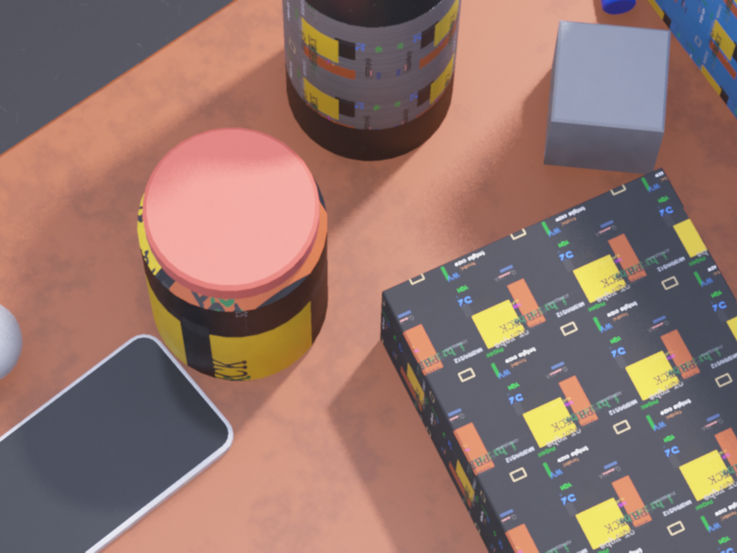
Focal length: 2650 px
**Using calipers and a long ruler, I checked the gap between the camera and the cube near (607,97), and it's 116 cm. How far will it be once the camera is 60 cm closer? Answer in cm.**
Going by the figure you gave, it's 56 cm.

